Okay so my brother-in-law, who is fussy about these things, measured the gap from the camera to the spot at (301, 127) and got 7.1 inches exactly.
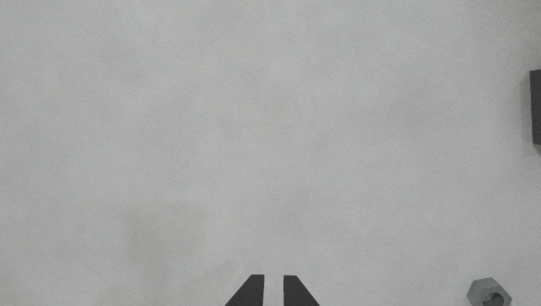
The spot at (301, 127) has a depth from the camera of 7.1 inches.
